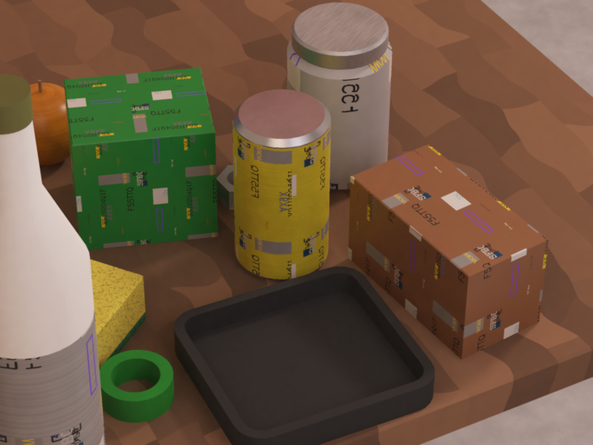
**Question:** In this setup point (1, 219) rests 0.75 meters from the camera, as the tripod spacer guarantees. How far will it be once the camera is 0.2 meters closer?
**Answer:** 0.55 meters

